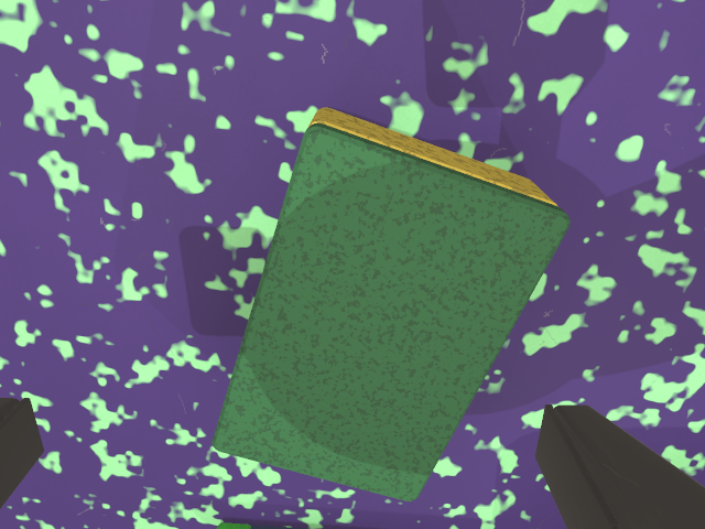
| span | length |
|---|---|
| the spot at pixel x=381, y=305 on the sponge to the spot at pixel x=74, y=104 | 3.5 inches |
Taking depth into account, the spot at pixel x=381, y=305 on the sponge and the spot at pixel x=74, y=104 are 3.5 inches apart.
